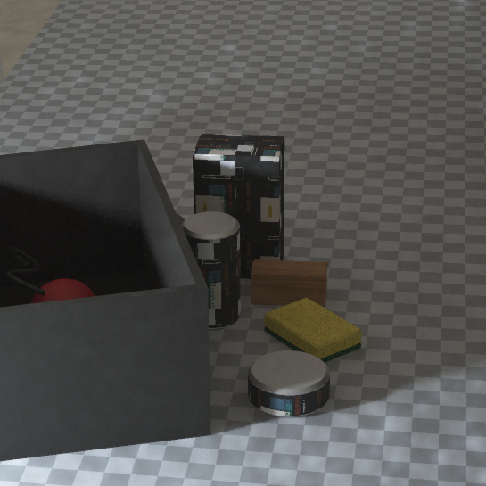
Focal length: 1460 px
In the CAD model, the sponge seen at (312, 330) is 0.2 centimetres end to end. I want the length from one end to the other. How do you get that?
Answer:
0.2 centimetres can't be right, so I'll go by the picture.
Depth: about 162.2 cm
Edge pixels: (276, 309), (349, 352)
Span in pixels = sqrt((349 - 276)^2 + (352 - 309)^2) = 85 px
Real span = depth * span in pixels / focal length = 162.2 * 85 / 1460 = 9.4 cm
